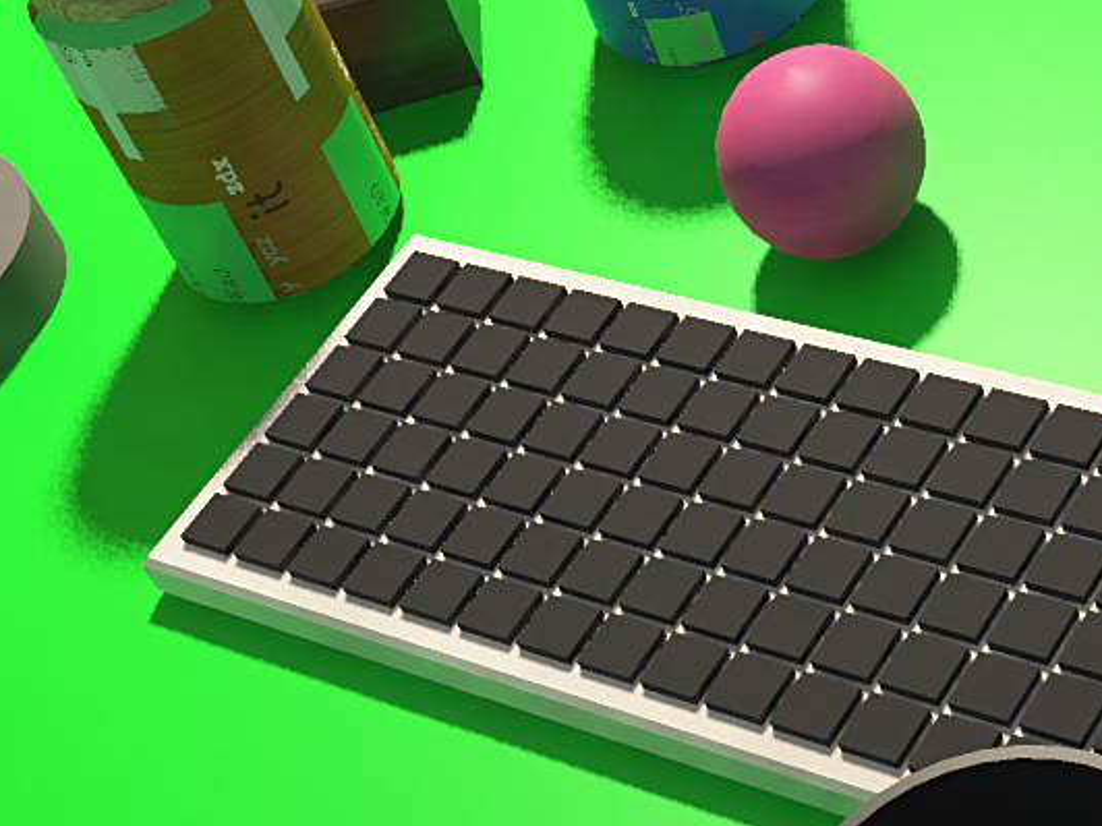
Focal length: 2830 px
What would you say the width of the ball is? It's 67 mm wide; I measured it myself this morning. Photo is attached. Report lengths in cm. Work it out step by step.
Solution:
Real size = 6.7 cm (your figure)
So the width is 6.7 cm.
